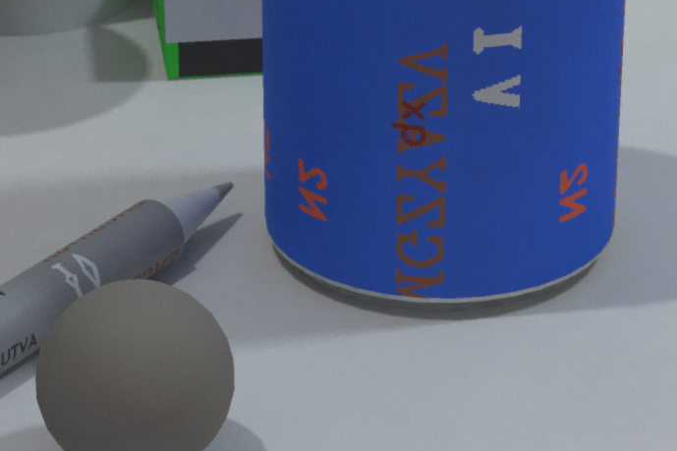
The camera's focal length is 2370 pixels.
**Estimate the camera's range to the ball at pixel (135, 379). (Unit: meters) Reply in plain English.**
It's roughly 0.399 m from the lens.

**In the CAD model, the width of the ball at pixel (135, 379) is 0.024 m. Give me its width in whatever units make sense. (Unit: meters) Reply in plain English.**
You said it's 0.024 m.

